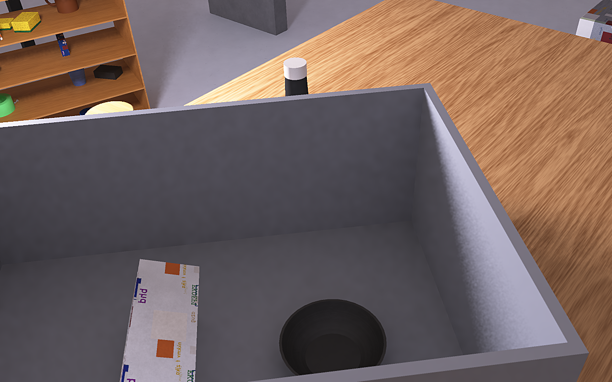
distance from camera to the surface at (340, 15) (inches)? 130.5
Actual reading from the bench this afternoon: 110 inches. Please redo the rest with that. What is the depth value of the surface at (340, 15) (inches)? 110
